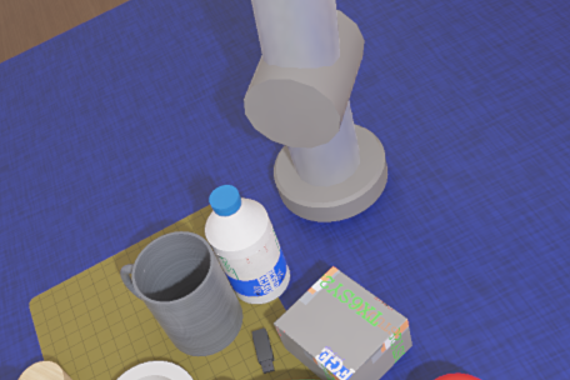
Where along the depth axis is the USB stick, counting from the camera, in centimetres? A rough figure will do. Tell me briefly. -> Roughly 78 centimetres from the viewpoint.
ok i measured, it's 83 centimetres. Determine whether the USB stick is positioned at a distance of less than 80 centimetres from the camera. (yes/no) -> No.
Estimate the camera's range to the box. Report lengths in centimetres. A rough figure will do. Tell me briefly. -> The camera is 76 centimetres from the box.
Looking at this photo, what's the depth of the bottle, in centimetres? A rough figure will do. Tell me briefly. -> It's 79 centimetres away.
